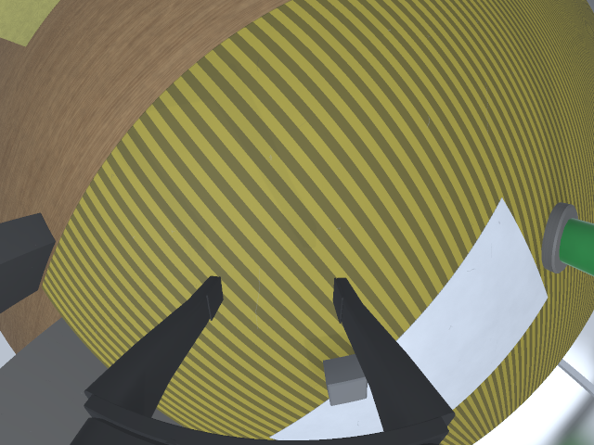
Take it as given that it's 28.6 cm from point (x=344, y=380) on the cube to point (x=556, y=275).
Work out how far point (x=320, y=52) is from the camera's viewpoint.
approx. 11.1 cm
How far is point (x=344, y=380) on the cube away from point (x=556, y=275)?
28.6 cm
